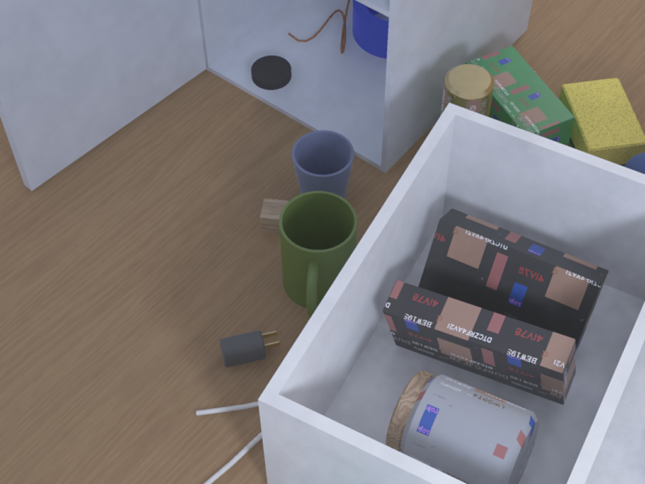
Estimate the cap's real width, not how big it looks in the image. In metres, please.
0.049

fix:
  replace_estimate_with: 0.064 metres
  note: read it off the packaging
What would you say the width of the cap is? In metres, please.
0.064

